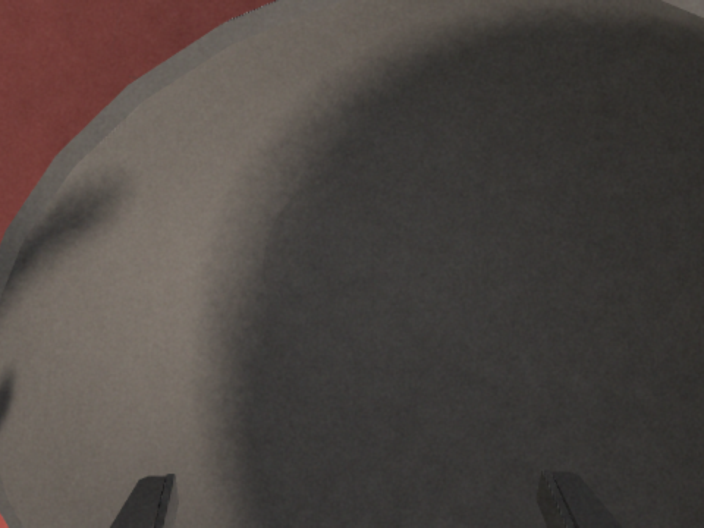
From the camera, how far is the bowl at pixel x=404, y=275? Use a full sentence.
The depth of the bowl at pixel x=404, y=275 is 202mm.
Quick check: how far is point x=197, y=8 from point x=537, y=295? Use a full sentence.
The segment joining point x=197, y=8 and point x=537, y=295 has a length of 127mm.
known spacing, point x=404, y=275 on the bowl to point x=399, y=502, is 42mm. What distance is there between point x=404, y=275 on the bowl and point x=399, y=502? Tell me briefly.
Straight-line distance, point x=404, y=275 on the bowl to point x=399, y=502: 42mm.
